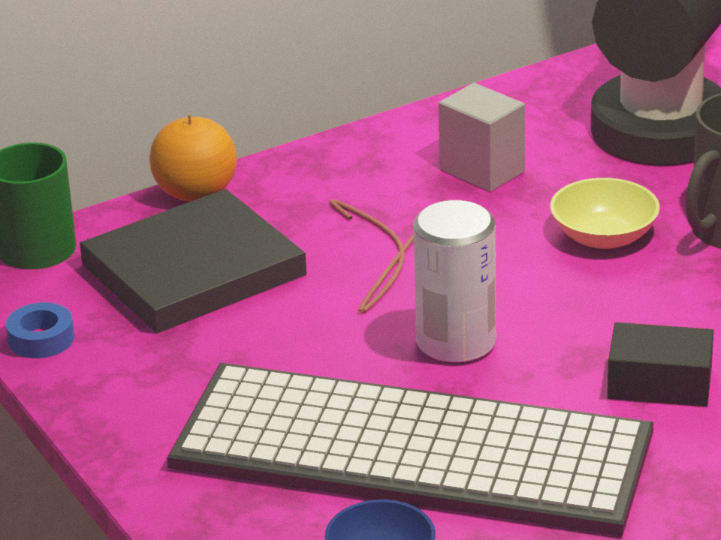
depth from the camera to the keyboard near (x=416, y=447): 188cm
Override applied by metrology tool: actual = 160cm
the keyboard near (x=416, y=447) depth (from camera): 160cm
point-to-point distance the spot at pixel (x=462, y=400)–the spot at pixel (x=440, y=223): 12cm
